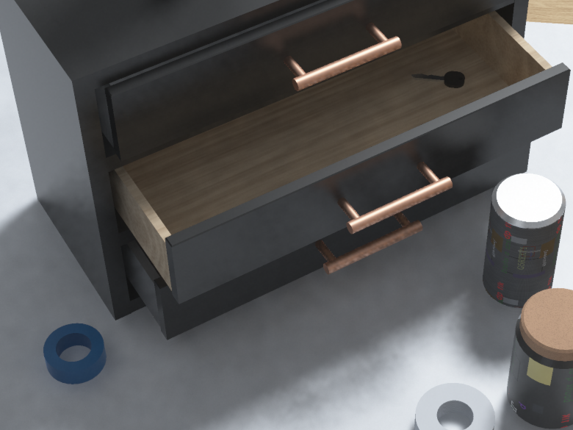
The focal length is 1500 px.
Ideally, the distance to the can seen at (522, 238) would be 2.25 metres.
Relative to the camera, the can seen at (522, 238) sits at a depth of 1.32 metres.
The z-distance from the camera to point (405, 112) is 1.41 metres.
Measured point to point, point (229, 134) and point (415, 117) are 0.17 metres apart.
